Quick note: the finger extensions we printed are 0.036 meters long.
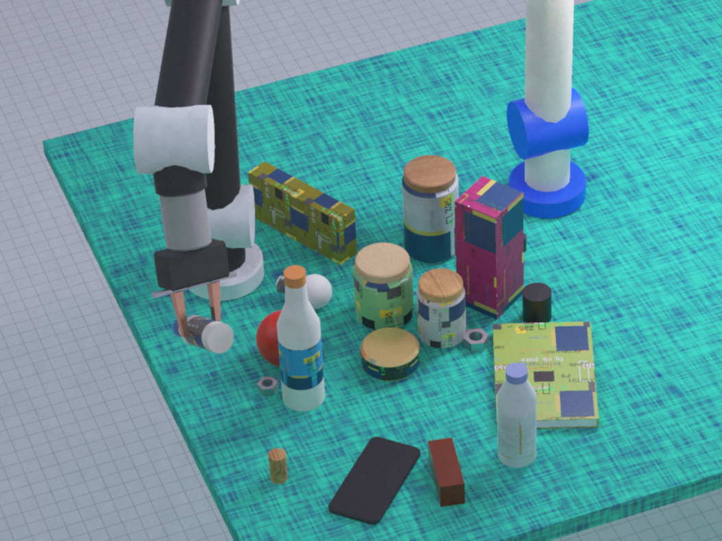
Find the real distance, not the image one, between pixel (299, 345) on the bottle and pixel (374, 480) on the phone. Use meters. 0.22 meters
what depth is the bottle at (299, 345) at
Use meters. 3.84 meters
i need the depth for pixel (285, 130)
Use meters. 4.42 meters
